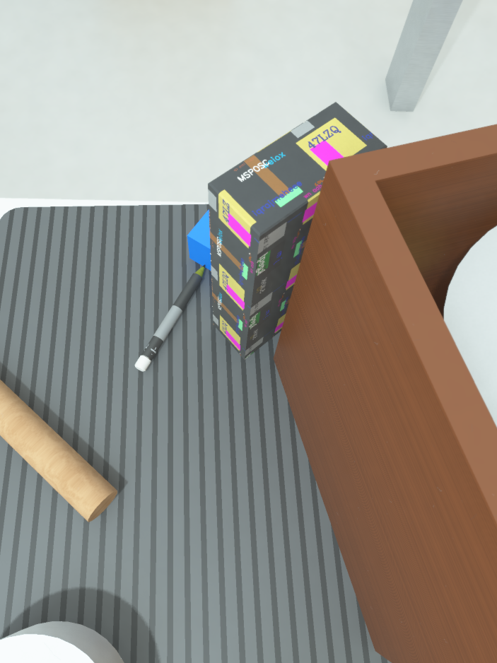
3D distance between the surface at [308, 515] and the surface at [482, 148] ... 25 centimeters
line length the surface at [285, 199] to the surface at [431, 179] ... 7 centimeters
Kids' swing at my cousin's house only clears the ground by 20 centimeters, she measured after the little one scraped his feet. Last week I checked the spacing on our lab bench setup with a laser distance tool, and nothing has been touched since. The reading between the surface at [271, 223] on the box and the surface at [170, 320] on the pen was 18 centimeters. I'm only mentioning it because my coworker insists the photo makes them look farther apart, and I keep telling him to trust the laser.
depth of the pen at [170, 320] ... 40 centimeters
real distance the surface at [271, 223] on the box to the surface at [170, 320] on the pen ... 18 centimeters
